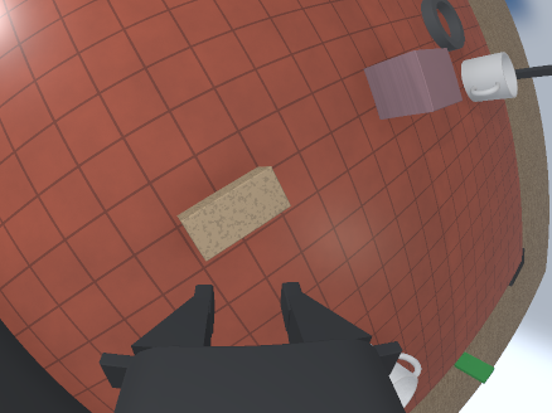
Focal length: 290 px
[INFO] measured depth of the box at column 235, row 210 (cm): 24.2
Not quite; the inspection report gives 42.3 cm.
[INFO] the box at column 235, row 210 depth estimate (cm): 42.3
